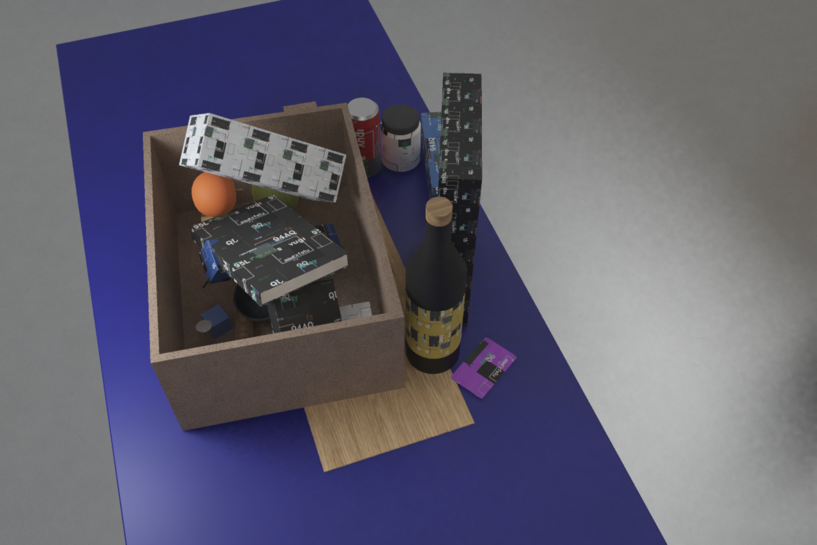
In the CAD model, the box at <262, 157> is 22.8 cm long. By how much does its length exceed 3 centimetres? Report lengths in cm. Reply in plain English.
Going by the figure you gave, it's 19.8 centimetres.
